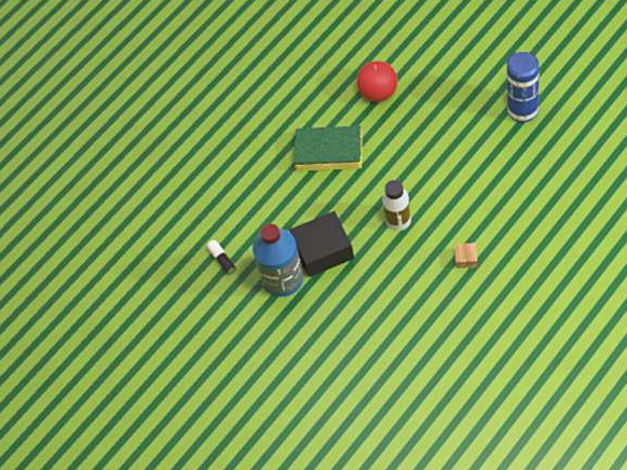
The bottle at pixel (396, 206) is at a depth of 2.43 m.
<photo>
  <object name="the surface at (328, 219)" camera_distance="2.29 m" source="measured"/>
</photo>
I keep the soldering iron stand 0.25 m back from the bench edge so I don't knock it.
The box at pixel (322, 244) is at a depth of 2.27 m.
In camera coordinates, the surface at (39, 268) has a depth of 2.35 m.
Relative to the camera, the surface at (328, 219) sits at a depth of 2.29 m.
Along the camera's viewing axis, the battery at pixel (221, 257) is 2.31 m out.
